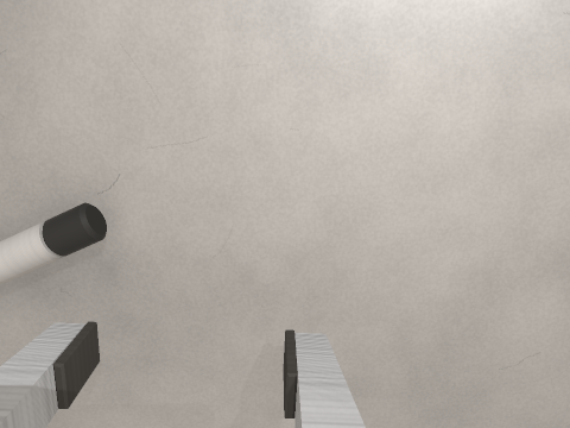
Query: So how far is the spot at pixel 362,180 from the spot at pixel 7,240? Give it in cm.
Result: I get 8.8 centimeters.
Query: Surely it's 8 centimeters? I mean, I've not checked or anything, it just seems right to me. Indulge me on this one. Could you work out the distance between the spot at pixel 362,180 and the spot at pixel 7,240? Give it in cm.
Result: Estimated: 8.8 centimeters.
